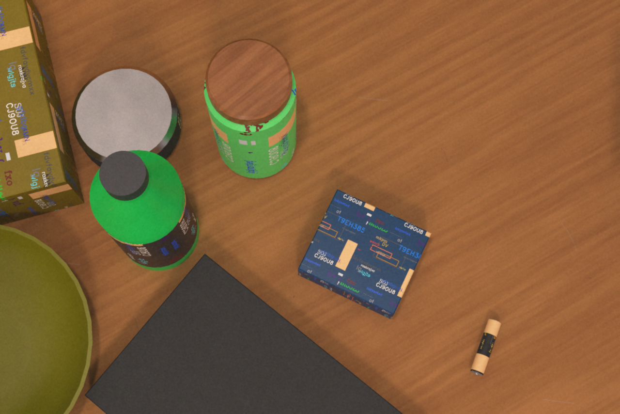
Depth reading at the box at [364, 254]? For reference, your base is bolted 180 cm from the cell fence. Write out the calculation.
Real span ≈ 8.2 cm
Edge pixels: (316, 231), (411, 276)
Span in the image = √((411 - 316)² + (276 - 231)²) = 105 px
Focal length ≈ 960 px
Distance from the camera = focal length · real span / span in the image = 960 · 8.2 / 105 = 75.0 cm
